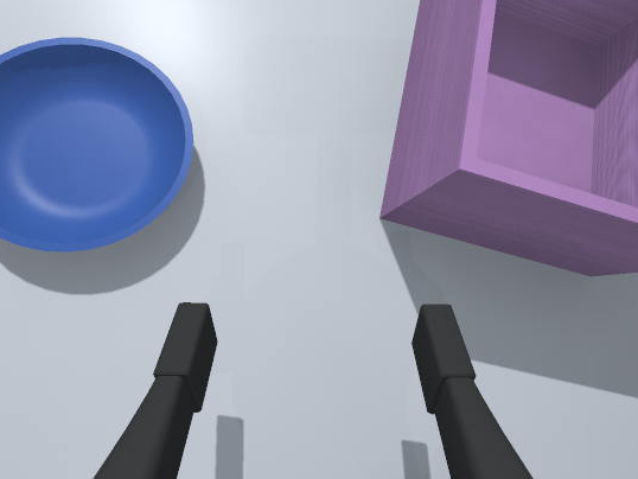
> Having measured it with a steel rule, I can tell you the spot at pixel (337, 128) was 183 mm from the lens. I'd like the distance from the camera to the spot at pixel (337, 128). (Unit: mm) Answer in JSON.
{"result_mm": 183}
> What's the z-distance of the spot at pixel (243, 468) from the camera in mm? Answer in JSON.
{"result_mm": 151}
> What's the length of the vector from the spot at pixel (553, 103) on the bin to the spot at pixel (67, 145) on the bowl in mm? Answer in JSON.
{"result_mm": 236}
